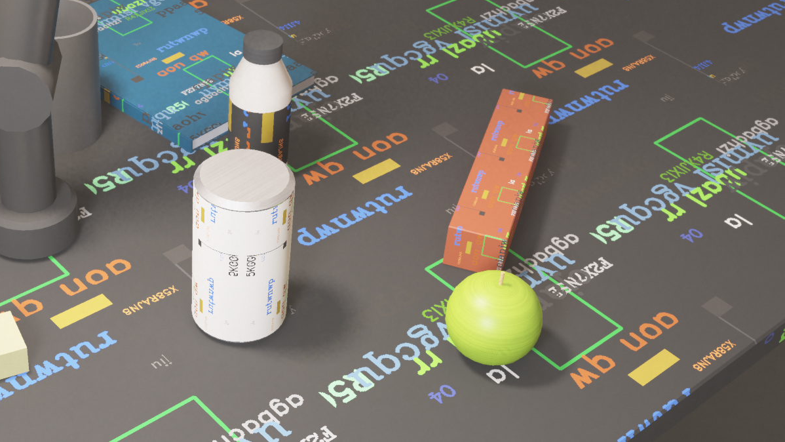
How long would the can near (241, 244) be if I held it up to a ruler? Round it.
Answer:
The longest visible dimension of the can near (241, 244) is 5 inches.
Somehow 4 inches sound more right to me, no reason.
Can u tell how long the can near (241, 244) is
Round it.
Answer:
Along its longest axis, the can near (241, 244) measures 5 inches.
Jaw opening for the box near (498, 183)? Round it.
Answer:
Measured across, the box near (498, 183) comes to 2 inches.
